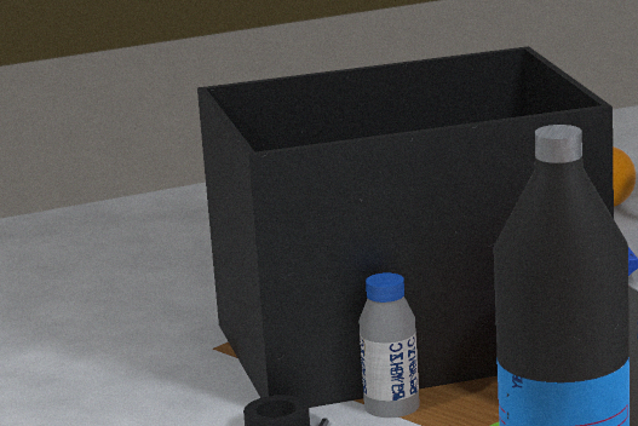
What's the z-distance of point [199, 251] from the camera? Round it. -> About 205 cm.
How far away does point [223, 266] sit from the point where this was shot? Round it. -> About 180 cm.
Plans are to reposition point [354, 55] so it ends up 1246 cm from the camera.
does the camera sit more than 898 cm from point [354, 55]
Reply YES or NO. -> NO.
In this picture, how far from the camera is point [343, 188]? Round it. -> About 164 cm.
